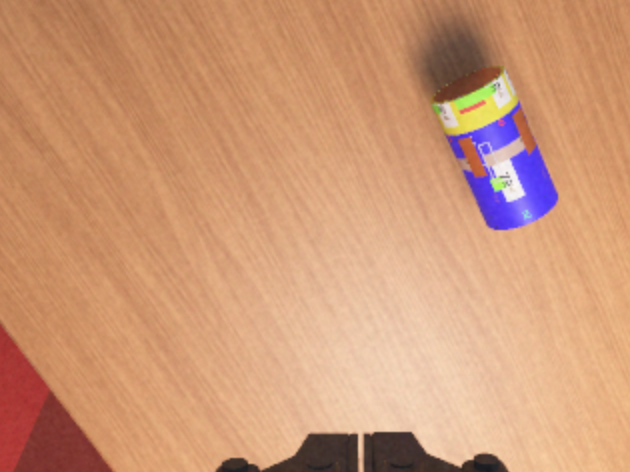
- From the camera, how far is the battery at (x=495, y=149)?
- 11 inches
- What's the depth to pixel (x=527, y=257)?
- 13 inches
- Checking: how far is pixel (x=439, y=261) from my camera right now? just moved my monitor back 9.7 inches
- 12.8 inches
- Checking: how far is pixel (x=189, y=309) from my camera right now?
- 12.5 inches
